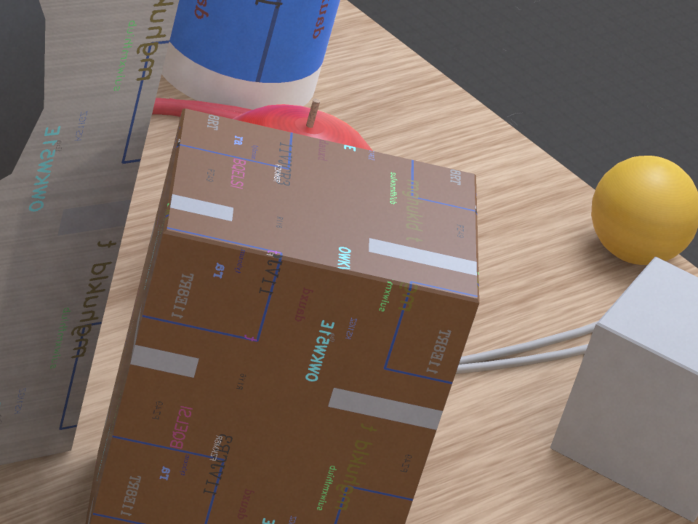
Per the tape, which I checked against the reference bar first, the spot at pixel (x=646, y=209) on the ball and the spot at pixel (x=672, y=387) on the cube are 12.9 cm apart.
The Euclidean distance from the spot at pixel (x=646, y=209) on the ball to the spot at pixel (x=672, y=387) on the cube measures 12.9 cm.
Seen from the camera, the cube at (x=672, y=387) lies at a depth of 84.2 cm.
